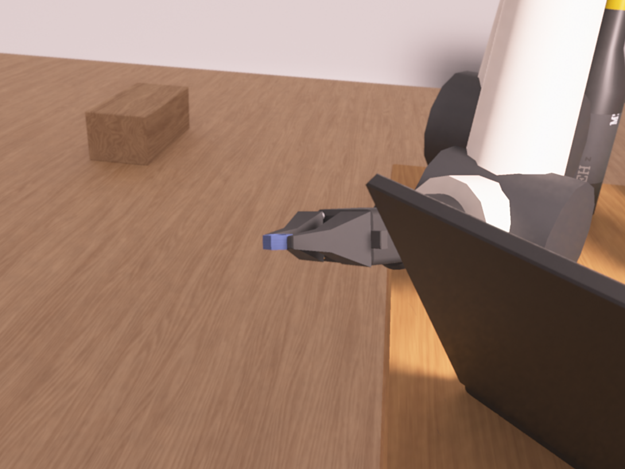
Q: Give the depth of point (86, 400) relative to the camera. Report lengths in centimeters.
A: Estimated at 152.9 centimeters.
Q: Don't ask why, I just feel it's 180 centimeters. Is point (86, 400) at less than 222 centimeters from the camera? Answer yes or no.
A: Yes.
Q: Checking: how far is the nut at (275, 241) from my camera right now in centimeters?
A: The camera is 37.1 centimeters from the nut at (275, 241).
